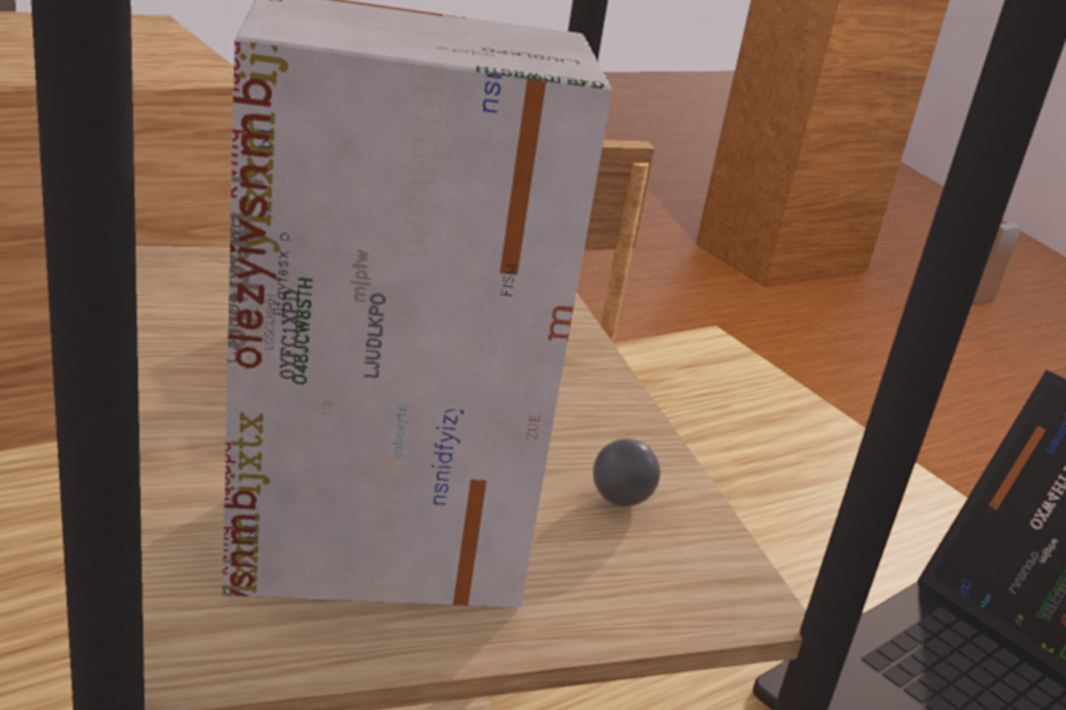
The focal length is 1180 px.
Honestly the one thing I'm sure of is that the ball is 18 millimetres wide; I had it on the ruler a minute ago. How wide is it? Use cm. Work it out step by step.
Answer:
True size ≈ 1.8 cm (your figure)
No estimate is needed, so the answer is 1.8 cm.
